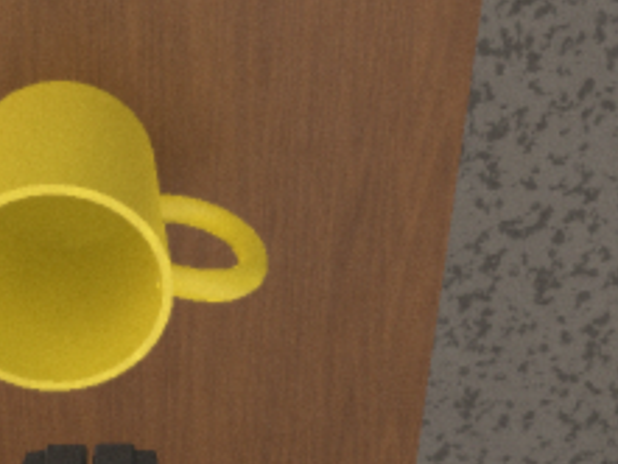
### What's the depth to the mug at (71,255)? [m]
I'd estimate 0.366 meters.

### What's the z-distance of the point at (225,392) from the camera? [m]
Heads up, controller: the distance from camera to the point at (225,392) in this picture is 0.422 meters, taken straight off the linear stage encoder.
Depth: 0.422 meters.

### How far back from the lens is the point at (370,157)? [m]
0.384 meters from the camera.

